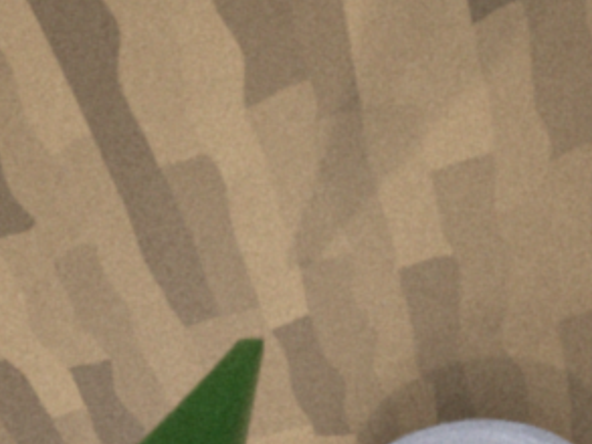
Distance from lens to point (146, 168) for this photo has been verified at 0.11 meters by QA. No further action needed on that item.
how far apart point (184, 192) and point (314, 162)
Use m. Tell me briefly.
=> Straight line: 0.033 meters.
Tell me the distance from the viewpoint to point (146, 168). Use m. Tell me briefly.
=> 0.11 meters from the camera.
